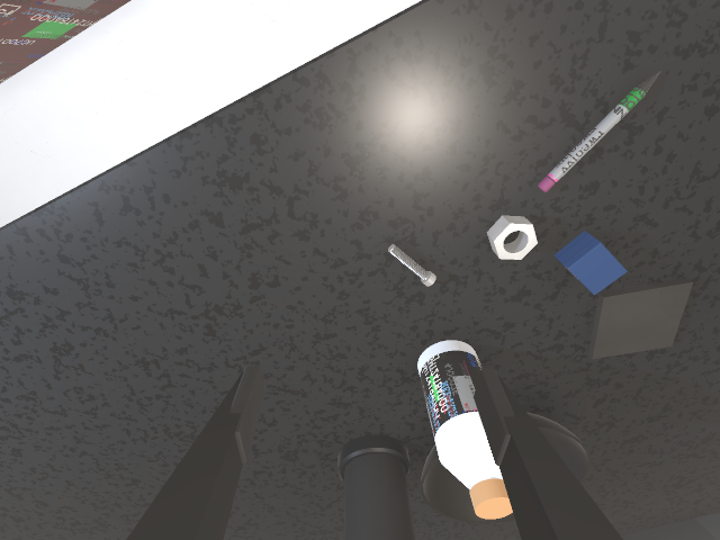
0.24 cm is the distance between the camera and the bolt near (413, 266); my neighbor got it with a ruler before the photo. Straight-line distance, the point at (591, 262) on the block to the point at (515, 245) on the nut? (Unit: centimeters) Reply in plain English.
approx 6 cm
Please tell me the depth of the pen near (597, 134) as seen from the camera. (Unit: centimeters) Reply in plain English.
Estimated at 26 cm.
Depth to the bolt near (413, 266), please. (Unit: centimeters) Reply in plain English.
0.24 cm can't be right. It looks like about 31 cm.
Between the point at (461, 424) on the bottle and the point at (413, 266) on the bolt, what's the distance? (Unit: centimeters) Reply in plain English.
My estimate is 13 cm.
